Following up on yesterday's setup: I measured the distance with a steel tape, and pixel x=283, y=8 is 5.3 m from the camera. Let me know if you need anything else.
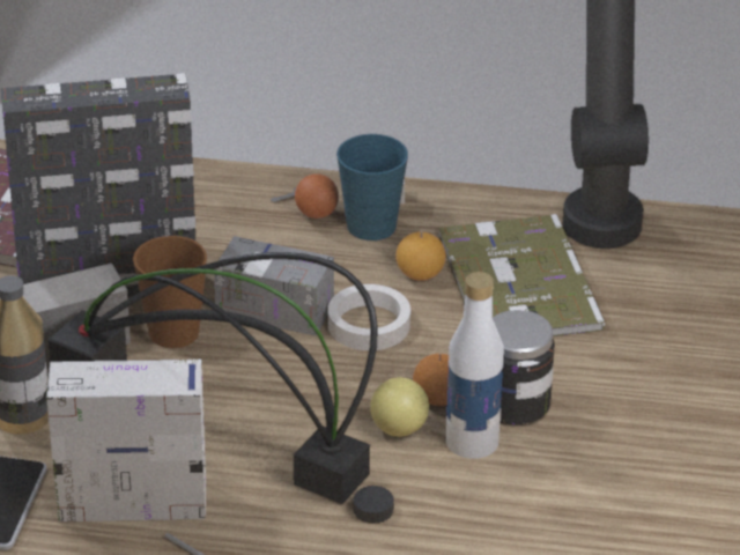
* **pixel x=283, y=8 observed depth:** 5.3 m.
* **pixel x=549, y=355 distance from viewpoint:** 2.88 m.
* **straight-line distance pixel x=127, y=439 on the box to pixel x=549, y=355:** 0.5 m.
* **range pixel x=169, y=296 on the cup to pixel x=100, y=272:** 0.1 m.
